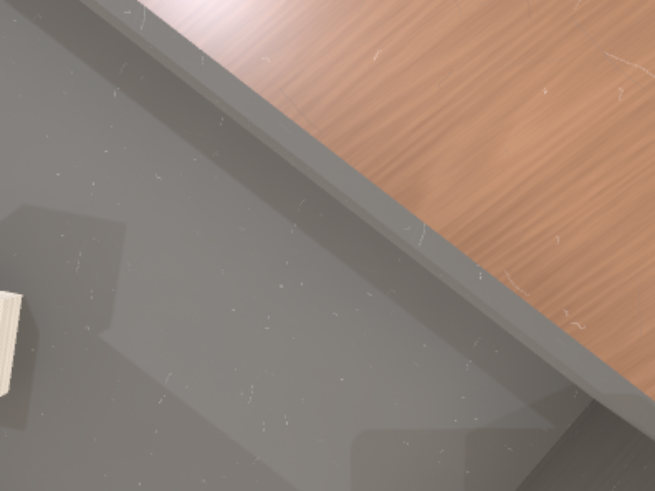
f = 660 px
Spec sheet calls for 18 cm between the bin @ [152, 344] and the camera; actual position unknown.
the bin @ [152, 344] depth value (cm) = 20.2
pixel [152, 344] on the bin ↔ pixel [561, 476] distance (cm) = 12.6
